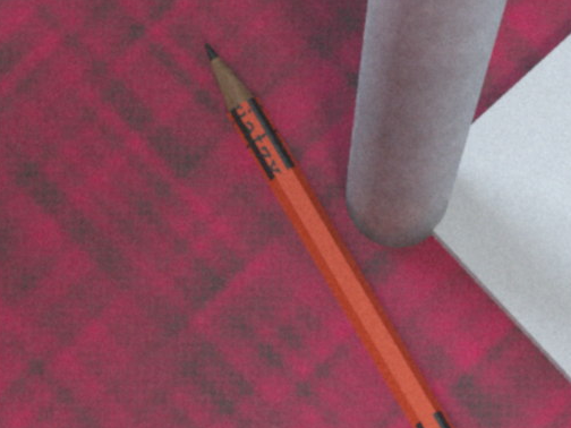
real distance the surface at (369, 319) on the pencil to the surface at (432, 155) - 115 mm
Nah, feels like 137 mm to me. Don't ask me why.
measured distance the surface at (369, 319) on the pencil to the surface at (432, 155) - 115 mm
